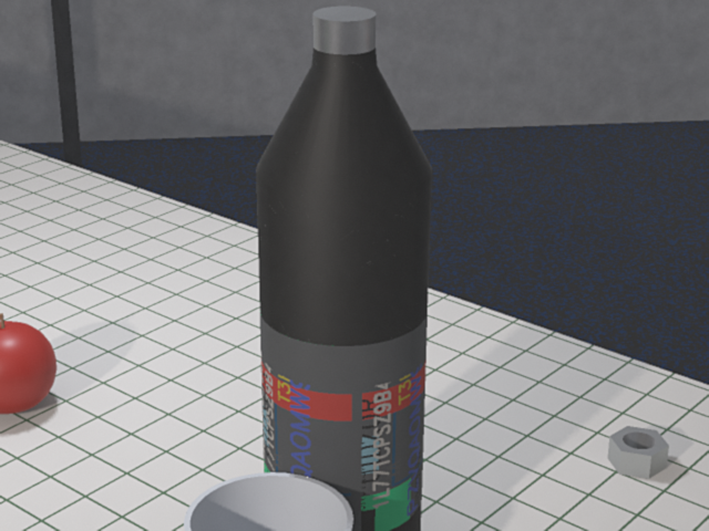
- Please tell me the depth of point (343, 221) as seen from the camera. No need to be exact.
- Approx. 25 inches.
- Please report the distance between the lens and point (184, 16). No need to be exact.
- Approx. 162 inches.
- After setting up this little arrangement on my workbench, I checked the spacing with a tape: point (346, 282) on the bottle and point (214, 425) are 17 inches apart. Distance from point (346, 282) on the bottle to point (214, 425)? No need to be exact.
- 17 inches.
